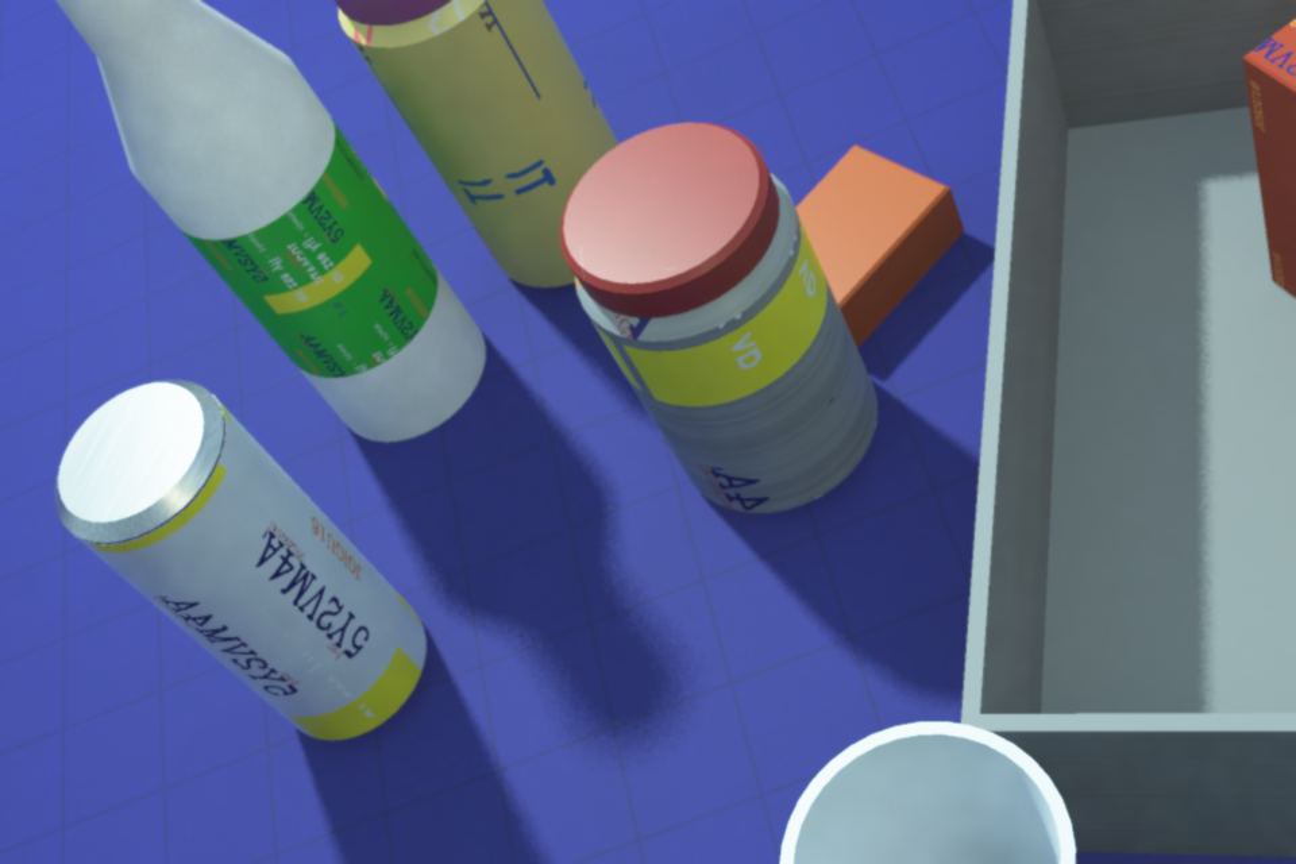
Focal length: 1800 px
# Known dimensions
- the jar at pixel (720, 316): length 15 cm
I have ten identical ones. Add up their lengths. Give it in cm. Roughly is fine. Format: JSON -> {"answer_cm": 150}
